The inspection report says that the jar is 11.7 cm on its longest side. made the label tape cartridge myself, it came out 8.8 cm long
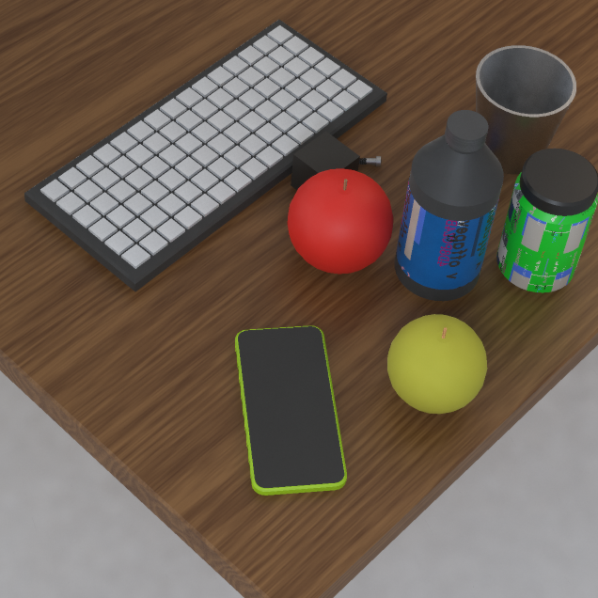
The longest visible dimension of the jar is 11.7 cm.
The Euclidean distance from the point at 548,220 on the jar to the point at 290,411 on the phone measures 24.1 cm.
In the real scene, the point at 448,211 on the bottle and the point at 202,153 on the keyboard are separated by 24.4 cm, point to point.
